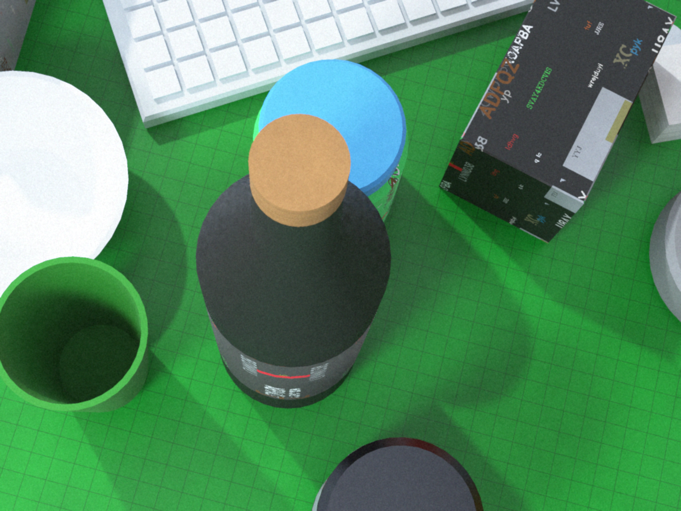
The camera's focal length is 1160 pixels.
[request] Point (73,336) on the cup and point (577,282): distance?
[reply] 278 mm
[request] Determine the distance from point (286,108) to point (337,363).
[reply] 130 mm
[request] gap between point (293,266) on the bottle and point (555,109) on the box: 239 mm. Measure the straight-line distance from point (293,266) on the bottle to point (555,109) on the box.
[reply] 239 mm
